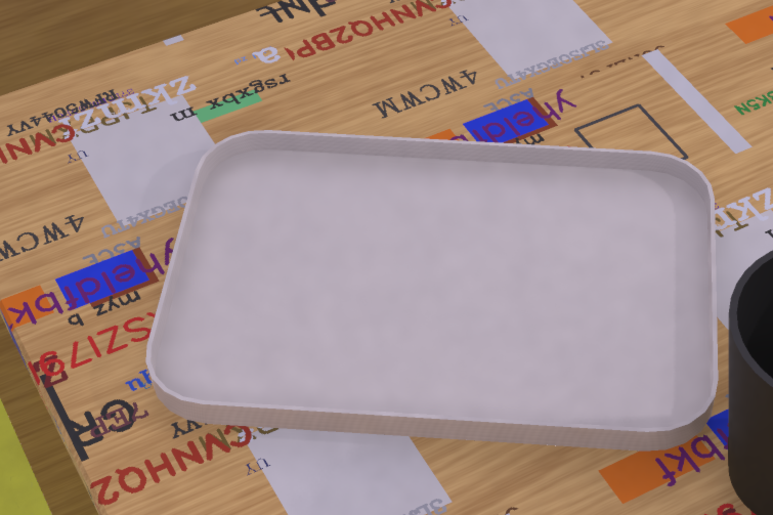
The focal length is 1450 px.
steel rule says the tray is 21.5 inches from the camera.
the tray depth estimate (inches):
21.5
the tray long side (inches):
8.1
